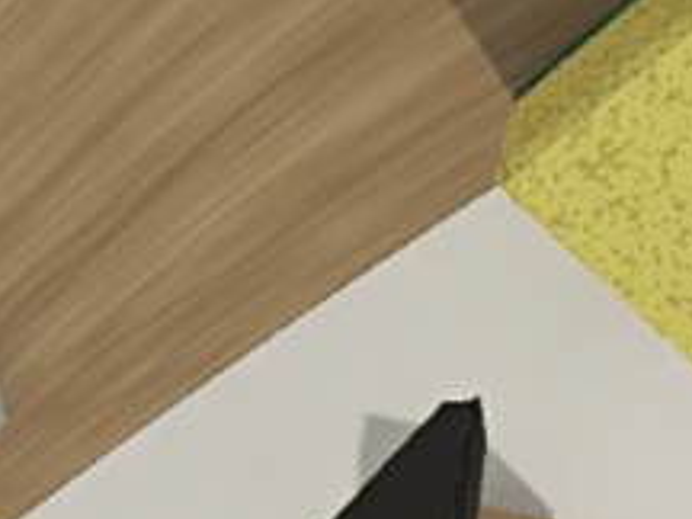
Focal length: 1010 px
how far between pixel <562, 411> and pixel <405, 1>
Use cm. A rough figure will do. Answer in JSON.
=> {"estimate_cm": 10}
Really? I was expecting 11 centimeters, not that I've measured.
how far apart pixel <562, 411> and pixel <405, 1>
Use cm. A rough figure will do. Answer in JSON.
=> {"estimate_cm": 10}
